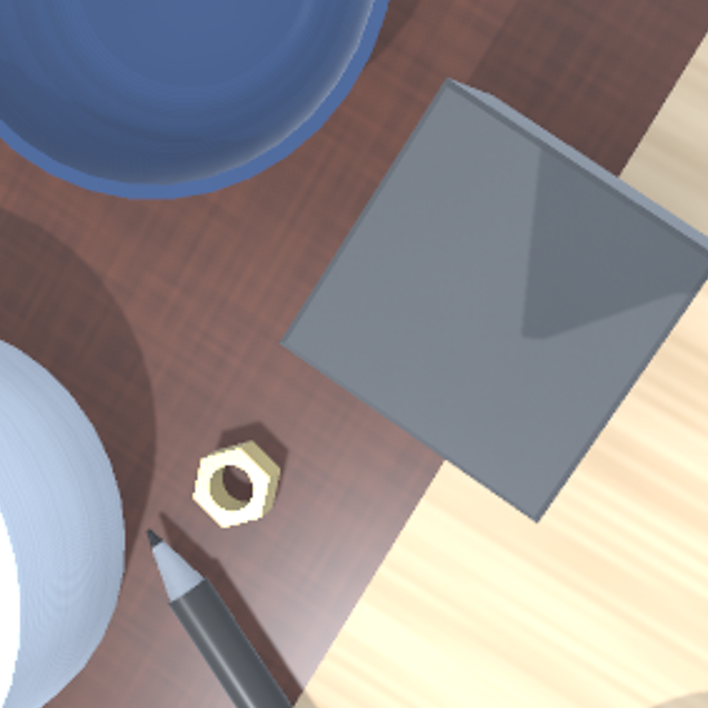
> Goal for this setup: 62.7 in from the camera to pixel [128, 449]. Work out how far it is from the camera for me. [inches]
12 in.
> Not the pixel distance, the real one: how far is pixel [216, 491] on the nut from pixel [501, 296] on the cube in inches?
4 in.
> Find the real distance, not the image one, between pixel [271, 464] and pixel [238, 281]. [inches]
1.6 in.
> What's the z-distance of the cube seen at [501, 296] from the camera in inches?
8.7 in.
